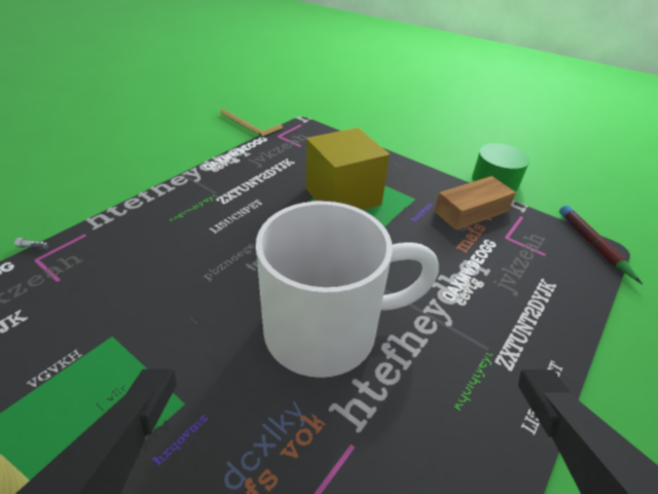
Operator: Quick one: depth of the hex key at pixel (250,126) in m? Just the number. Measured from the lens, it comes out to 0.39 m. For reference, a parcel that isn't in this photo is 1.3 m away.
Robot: 0.39
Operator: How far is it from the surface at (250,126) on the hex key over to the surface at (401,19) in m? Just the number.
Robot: 0.44
